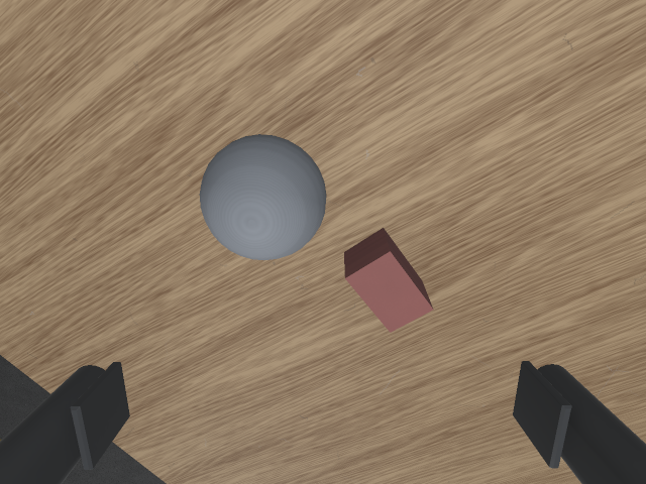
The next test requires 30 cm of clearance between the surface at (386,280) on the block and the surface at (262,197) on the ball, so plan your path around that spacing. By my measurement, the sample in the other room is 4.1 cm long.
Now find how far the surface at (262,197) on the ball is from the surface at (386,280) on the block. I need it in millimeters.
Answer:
about 80 millimetres
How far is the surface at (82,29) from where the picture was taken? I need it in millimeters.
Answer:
about 164 millimetres
